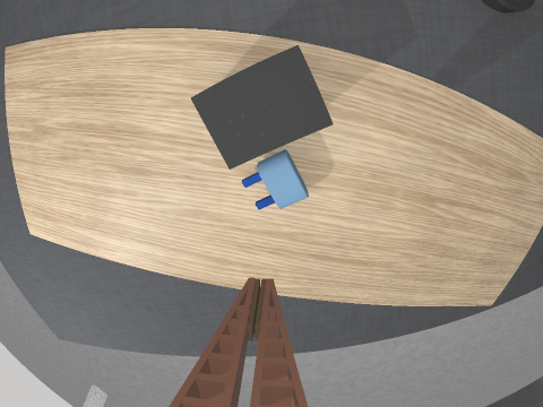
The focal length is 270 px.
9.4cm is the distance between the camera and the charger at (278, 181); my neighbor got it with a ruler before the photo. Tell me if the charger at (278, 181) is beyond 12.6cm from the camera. no
